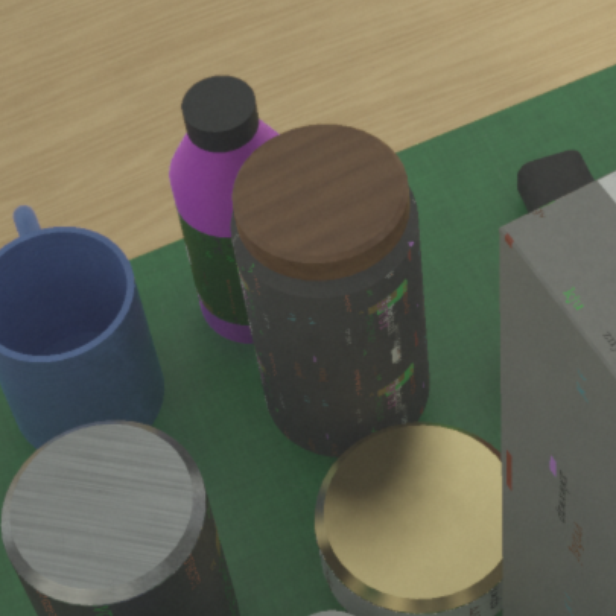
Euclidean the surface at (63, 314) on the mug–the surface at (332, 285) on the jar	7.1in.
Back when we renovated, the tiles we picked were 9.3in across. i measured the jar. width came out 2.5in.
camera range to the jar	24in.
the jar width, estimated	2.5in.
